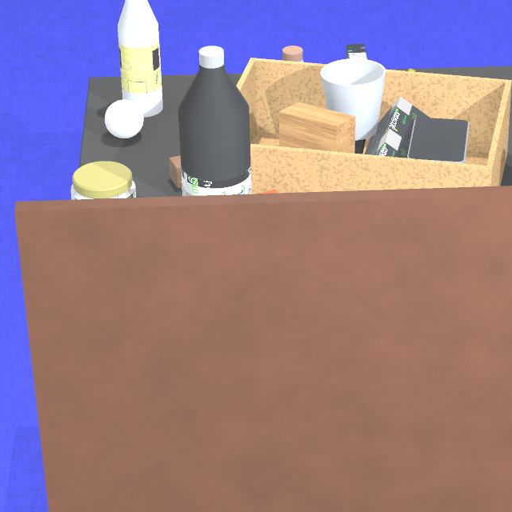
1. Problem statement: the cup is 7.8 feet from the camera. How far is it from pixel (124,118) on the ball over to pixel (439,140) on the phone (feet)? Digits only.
1.6
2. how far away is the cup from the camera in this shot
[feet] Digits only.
7.8
